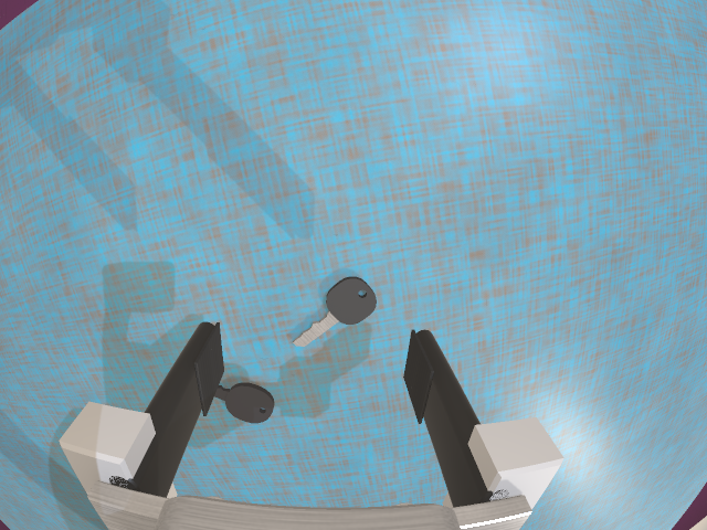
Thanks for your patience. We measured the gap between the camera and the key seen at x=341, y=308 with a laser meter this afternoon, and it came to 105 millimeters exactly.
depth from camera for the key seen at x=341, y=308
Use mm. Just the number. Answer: 105
